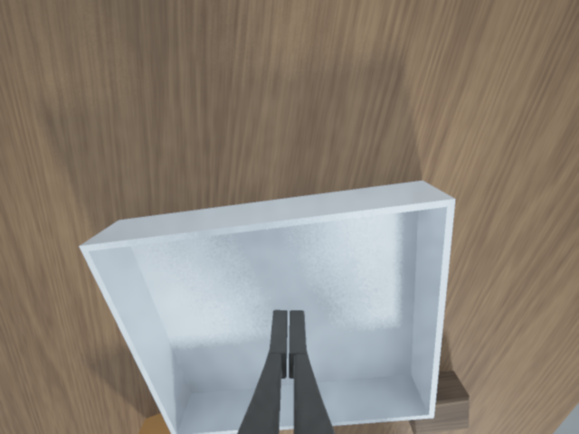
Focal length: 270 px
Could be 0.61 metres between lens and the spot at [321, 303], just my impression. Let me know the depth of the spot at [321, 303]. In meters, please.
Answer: 0.159 metres
